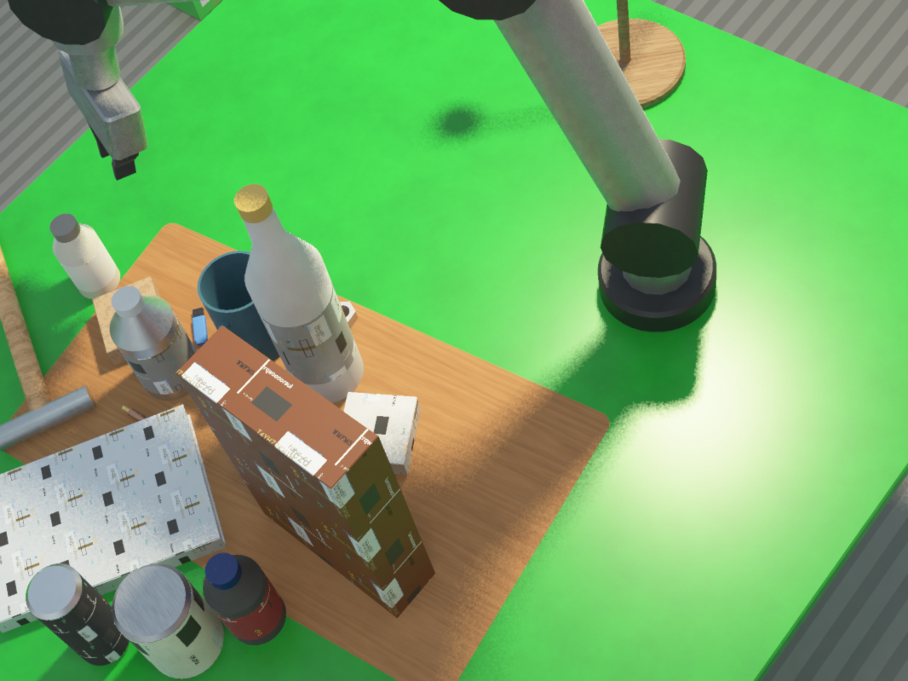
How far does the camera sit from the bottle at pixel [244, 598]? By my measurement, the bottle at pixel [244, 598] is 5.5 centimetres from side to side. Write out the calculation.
True size = 5.5 cm, as given
Edge pixels: (218, 616), (268, 578)
Size in pixels = sqrt((268 - 218)^2 + (616 - 578)^2) = 63 px
Focal length: about 1360 px
Distance from the camera = focal length * true size / size in pixels = 1360 * 5.5 / 63 = 118.7 cm
